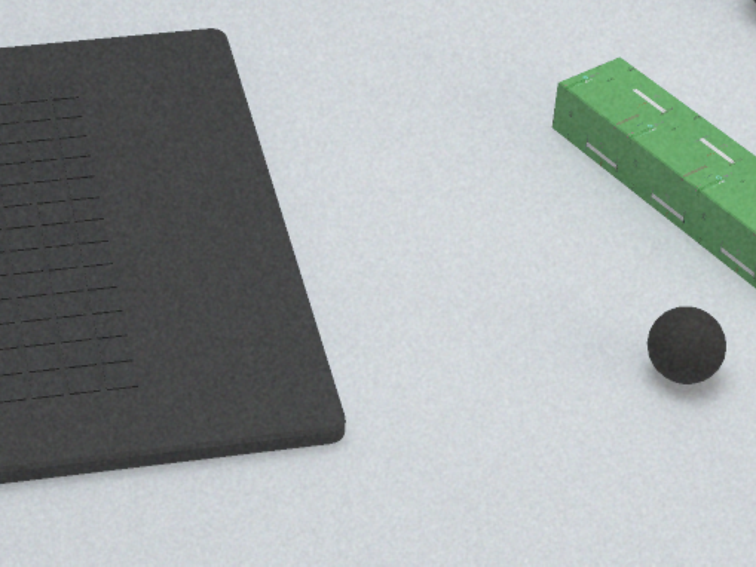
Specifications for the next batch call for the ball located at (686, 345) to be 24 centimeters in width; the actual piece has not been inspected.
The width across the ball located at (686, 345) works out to 3.8 centimeters.
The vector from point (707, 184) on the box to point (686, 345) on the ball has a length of 13.1 centimeters.
